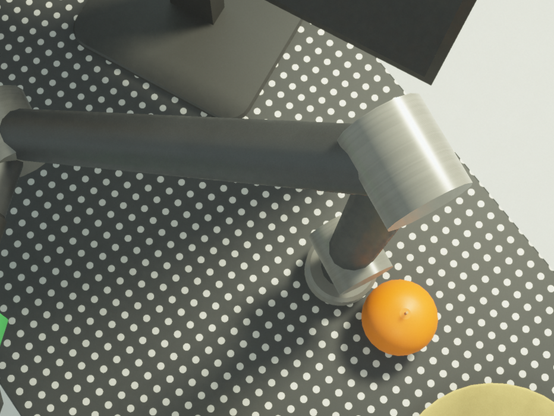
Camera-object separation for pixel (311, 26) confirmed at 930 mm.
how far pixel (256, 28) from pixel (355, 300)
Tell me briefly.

Straight line: 318 mm.

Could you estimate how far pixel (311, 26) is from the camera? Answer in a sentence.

It's 930 mm.

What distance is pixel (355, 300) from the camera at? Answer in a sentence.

The camera is 840 mm from pixel (355, 300).

